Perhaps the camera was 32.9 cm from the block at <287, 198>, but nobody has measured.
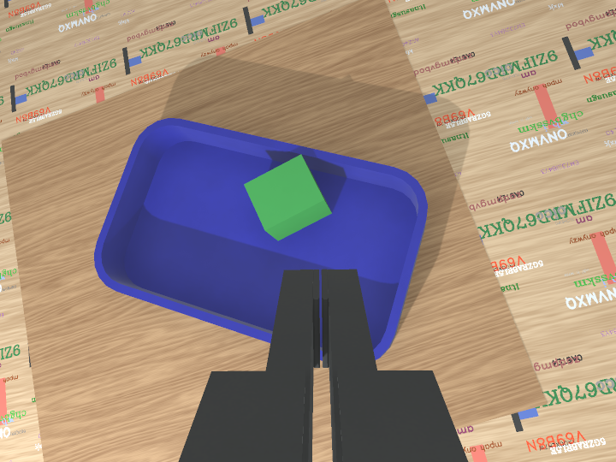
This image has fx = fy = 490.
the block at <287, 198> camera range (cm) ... 44.2
